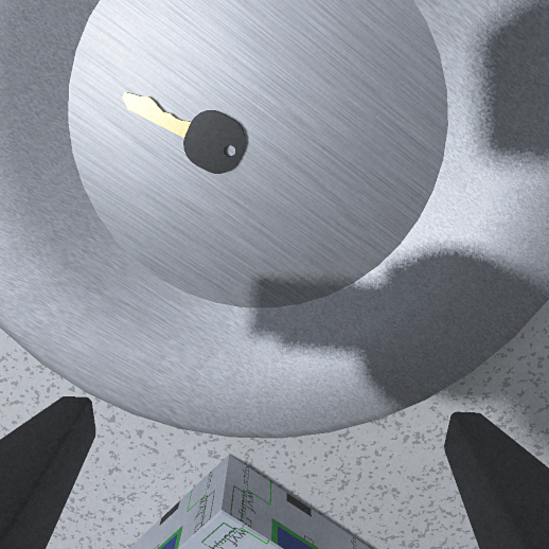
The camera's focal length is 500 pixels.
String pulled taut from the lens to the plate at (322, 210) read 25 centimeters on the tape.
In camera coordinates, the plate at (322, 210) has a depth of 25 centimeters.
